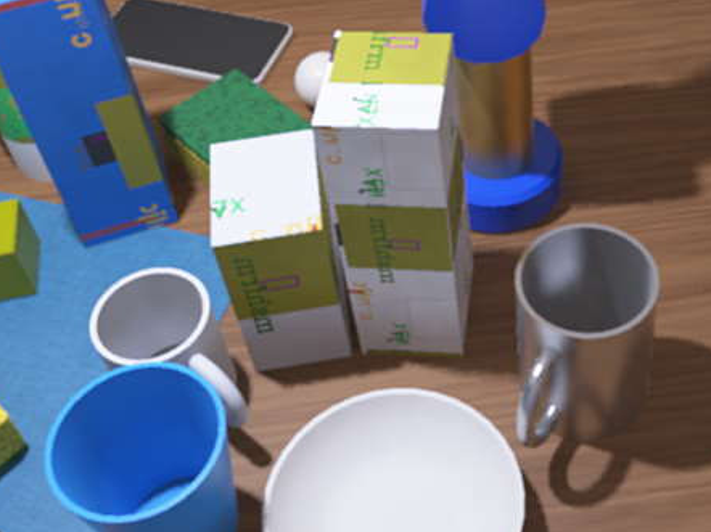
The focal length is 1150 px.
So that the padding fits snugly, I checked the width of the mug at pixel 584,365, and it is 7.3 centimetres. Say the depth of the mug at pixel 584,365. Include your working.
True size = 7.3 cm (your figure)
Edge pixels: (519, 336), (654, 334)
Apparent size = √((654 - 519)² + (336 - 334)²) = 135 px
Depth = focal length × true size / apparent size = 1150 × 7.3 / 135 = 62.2 cm
